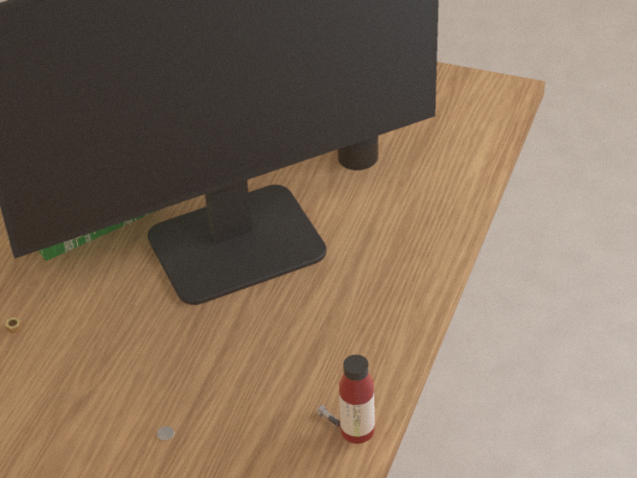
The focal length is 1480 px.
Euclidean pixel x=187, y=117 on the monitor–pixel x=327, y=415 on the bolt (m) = 0.42
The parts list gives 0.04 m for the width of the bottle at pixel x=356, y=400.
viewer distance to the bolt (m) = 1.81
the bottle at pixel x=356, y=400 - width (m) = 0.04
